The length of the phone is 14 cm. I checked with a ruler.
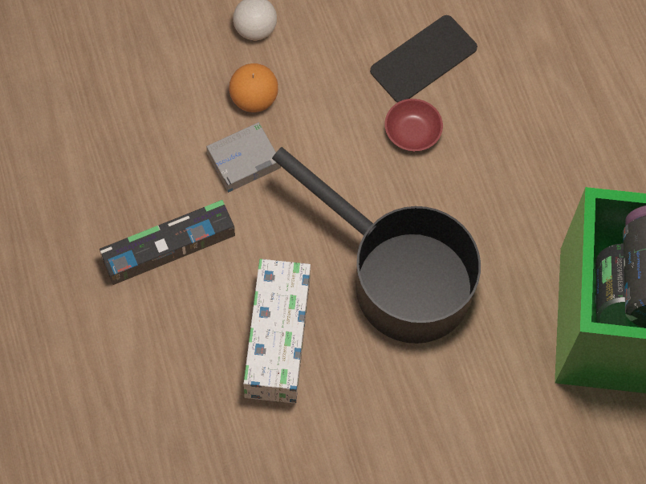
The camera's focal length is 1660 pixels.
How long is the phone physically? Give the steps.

True size = 14.0 cm (given)
So the length is 14.0 cm.
